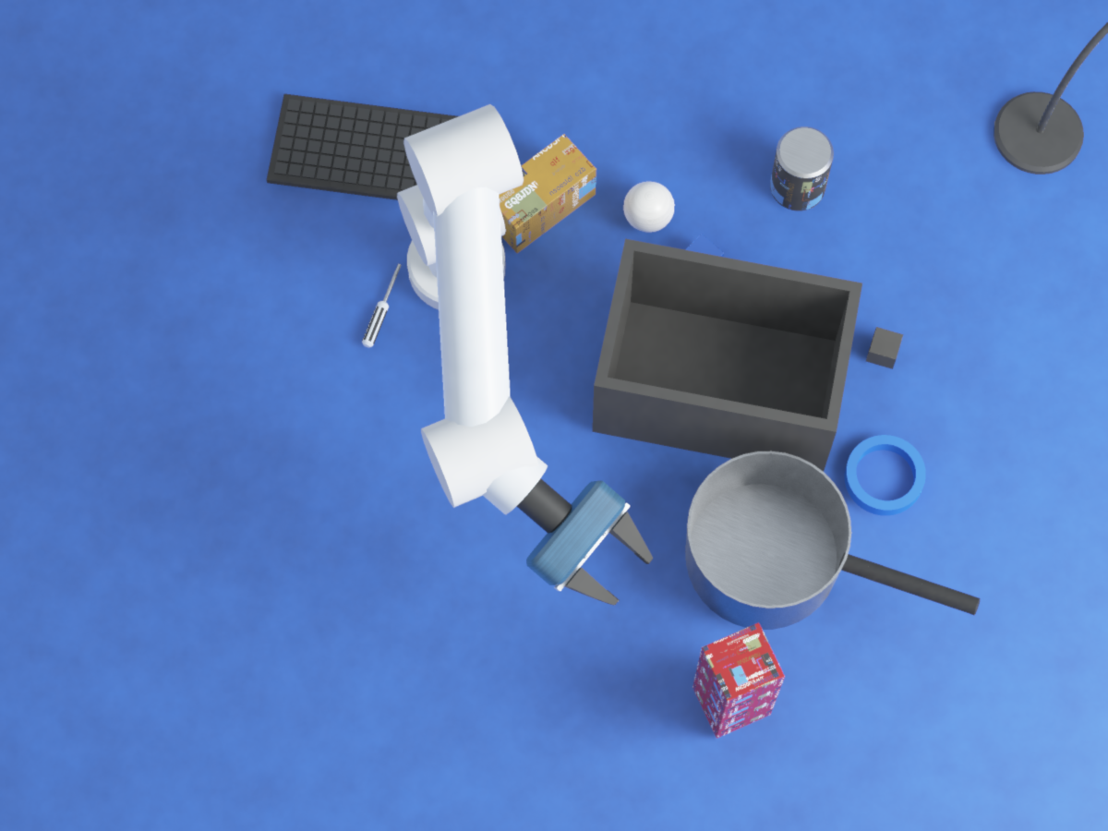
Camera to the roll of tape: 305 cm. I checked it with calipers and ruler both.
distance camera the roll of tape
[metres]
From what you told me, 3.05 m.
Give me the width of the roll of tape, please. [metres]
0.1 m
